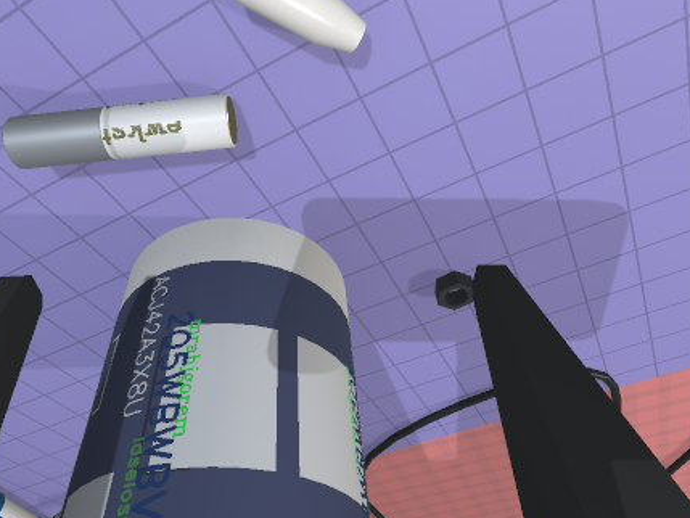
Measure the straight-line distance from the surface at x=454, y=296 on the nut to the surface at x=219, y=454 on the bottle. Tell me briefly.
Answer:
Close to 0.087 m.
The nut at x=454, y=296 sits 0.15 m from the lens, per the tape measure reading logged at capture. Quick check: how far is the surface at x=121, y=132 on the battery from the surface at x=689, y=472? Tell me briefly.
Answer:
I get 0.27 m.
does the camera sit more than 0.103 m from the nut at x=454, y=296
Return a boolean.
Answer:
True
